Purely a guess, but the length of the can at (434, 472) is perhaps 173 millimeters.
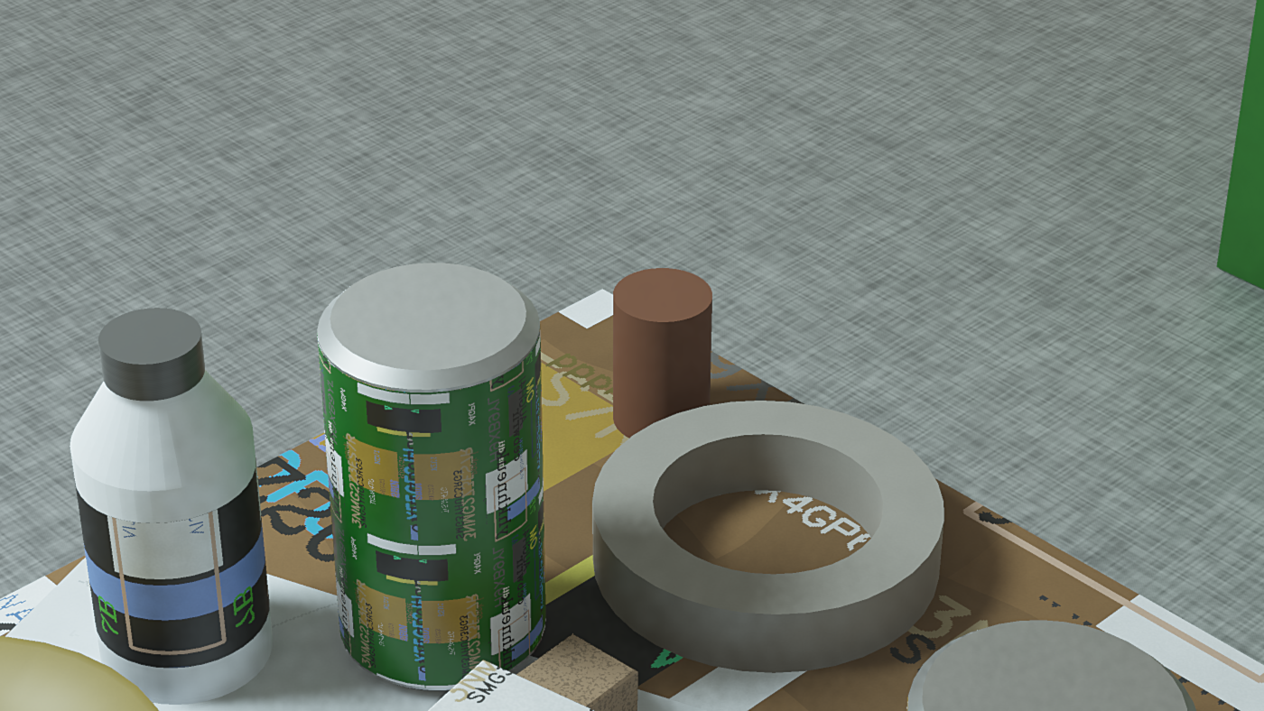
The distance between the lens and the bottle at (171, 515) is 786 millimeters.
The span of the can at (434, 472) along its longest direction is 133 millimeters.
